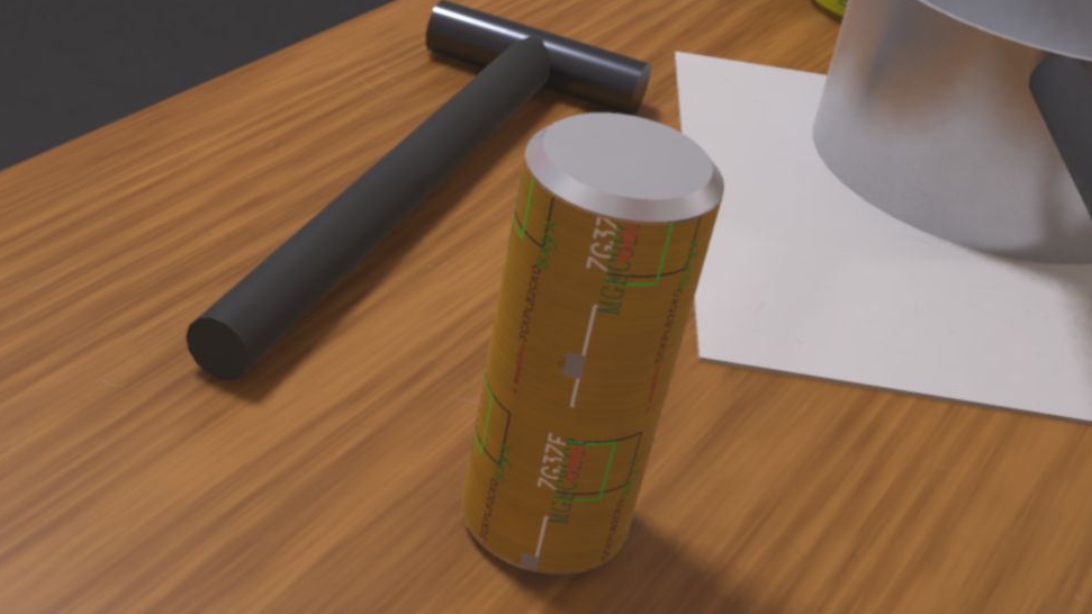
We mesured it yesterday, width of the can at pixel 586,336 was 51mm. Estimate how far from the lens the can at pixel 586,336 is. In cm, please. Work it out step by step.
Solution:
Physical span ~ 5.1 cm, as given
Endpoints: (495, 318), (673, 368)
Apparent span = sqrt((673 - 495)**2 + (368 - 318)**2) = 185 px
Focal length ~ 1400 px
Depth = focal length * physical span / apparent span = 1400 * 5.1 / 185 = 38.6 cm
